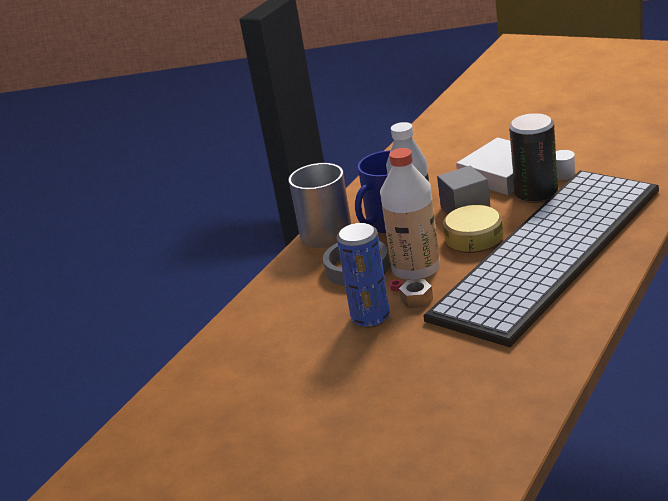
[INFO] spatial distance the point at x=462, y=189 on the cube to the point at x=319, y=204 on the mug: 0.2 m
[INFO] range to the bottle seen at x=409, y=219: 1.5 m
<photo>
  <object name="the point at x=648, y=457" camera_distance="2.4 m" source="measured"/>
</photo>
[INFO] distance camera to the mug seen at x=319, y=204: 1.7 m
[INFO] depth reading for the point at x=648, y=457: 2.4 m
